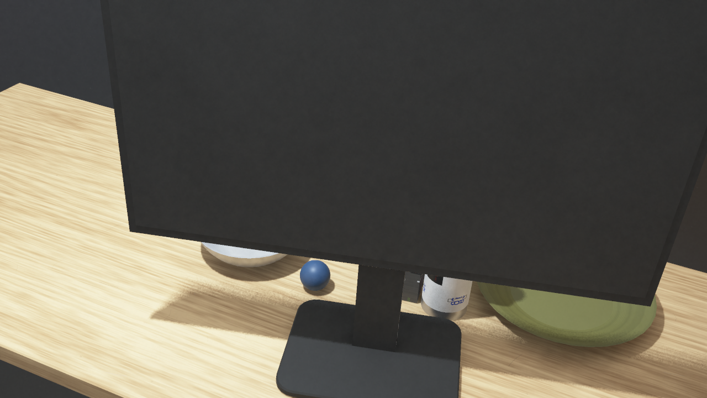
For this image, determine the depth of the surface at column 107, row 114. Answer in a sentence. In camera coordinates, the surface at column 107, row 114 has a depth of 144.9 centimeters.
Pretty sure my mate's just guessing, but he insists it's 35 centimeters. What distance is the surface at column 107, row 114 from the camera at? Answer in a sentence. Seen from the camera, the surface at column 107, row 114 lies at a depth of 144.9 centimeters.
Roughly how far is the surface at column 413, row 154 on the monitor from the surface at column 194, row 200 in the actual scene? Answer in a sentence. From the surface at column 413, row 154 on the monitor to the surface at column 194, row 200 it is 26.1 centimeters.
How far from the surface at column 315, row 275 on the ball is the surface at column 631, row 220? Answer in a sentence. Measured point to point, the surface at column 315, row 275 on the ball and the surface at column 631, row 220 are 42.8 centimeters apart.
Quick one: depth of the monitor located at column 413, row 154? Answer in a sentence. Relative to the camera, the monitor located at column 413, row 154 sits at a depth of 77.8 centimeters.
